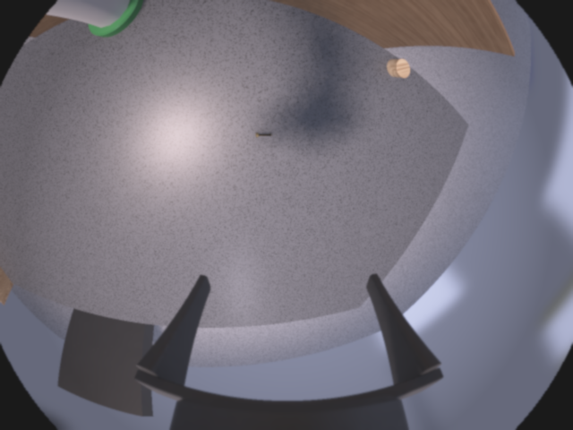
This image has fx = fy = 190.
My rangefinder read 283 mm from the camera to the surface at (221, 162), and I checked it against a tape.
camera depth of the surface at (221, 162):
283 mm
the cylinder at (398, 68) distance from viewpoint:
223 mm
